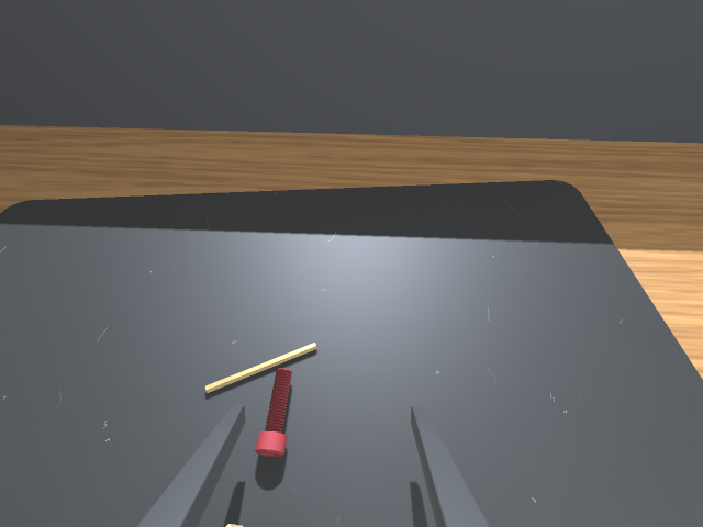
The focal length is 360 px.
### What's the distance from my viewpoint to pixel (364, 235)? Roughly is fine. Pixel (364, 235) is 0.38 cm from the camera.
It looks closer to 24 cm, so I'd double-check that 0.38 cm.

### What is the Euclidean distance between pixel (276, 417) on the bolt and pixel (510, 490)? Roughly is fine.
Around 10 cm

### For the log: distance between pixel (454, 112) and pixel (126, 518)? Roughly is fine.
Around 51 cm

